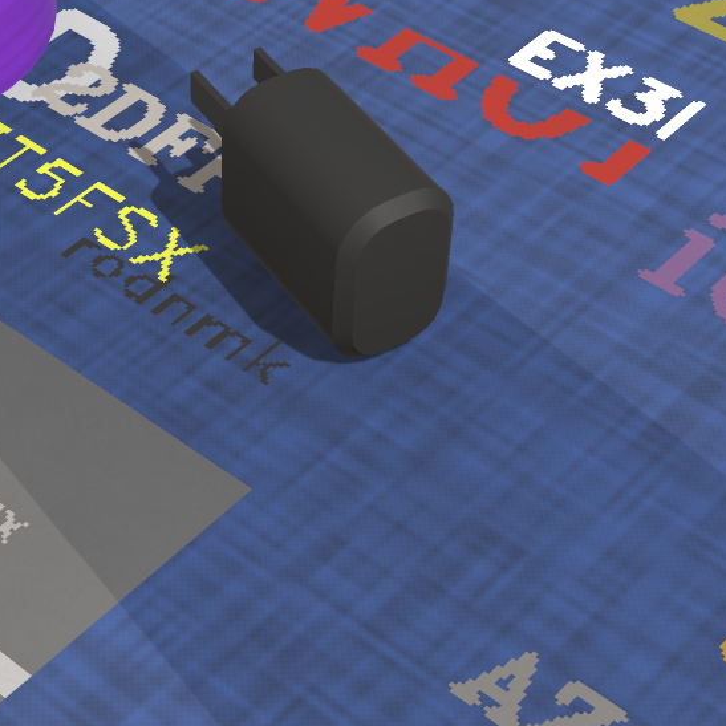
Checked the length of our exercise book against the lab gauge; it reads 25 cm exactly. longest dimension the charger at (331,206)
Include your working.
Distance ~ 35.1 cm
Opposite edges: (239, 98), (433, 319)
Size in the image = sqrt((433 - 239)**2 + (319 - 98)**2) = 294 px
Focal length ~ 2120 px
Actual size = distance * size in the image / focal length = 35.1 * 294 / 2120 = 4.9 cm
